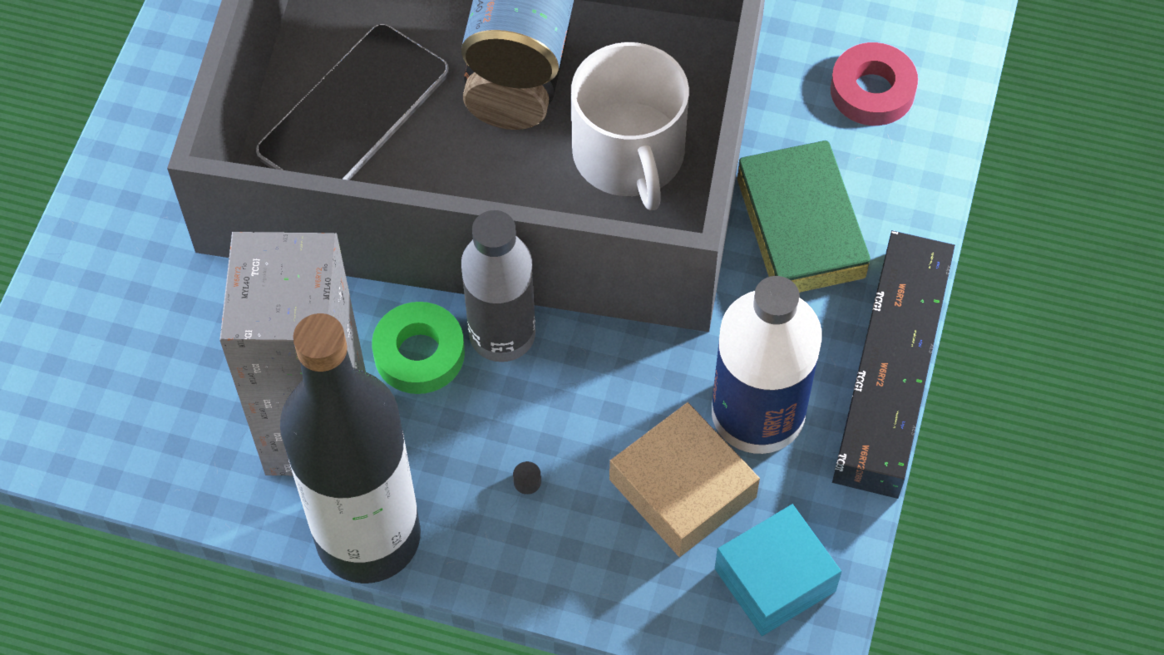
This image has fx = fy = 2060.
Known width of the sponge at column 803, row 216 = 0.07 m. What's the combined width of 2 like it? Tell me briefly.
Going by the figure you gave, it's 0.14 m.

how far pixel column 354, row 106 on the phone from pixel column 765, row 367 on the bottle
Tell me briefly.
Straight line: 0.4 m.

